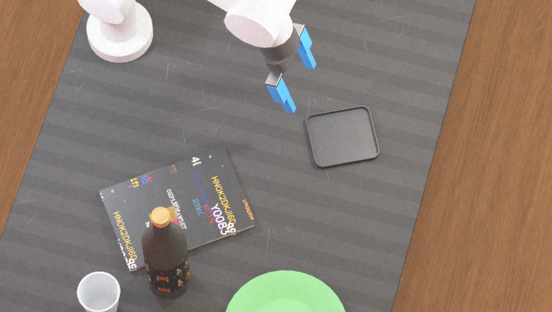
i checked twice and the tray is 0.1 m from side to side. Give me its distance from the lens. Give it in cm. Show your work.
True size = 10.0 cm, as given
Edge pixels: (310, 142), (374, 131)
Size in pixels = √((374 − 310)² + (142 − 131)²) = 65 px
Focal length ≈ 1880 px
Distance = focal length × true size / size in pixels = 1880 × 10.0 / 65 = 289.2 cm
